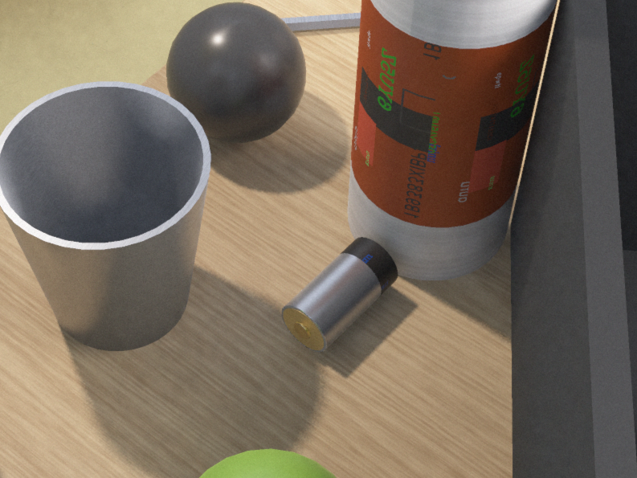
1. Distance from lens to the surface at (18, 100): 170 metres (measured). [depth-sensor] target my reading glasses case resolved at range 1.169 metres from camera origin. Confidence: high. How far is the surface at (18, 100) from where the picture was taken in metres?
170 metres can't be right. It looks like about 1.866 metres.
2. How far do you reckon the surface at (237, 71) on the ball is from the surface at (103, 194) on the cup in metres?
0.082 metres or so.
